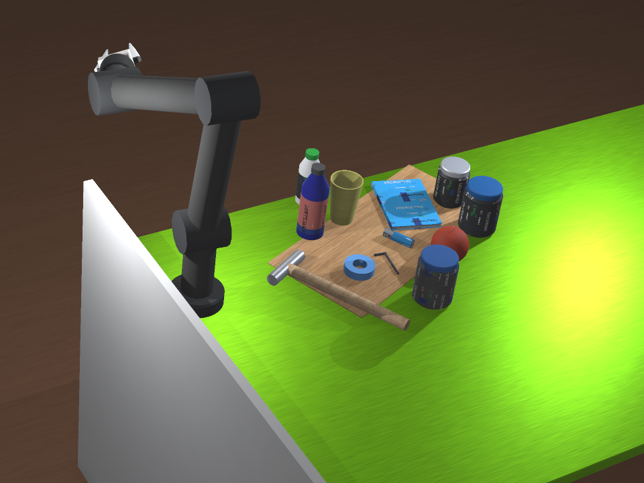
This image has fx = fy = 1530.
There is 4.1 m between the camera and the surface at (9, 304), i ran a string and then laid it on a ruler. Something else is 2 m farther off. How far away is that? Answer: Going by the figure you gave, it's 6.1 m.
